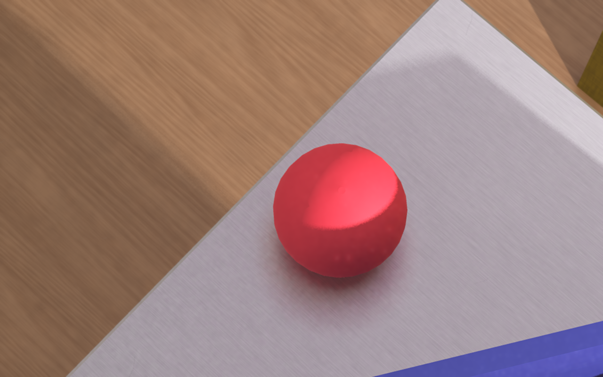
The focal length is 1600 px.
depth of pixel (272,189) It's roughly 86.8 cm from the lens.
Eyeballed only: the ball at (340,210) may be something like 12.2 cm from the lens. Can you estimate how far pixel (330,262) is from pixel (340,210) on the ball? Close to 2.9 cm.
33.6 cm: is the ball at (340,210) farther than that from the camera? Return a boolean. True
